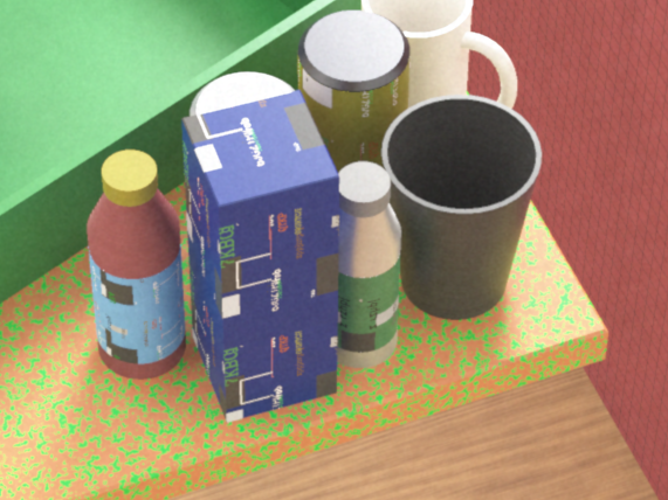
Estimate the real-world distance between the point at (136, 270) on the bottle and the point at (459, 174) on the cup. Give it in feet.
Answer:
0.7
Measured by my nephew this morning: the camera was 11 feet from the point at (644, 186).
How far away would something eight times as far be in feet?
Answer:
88
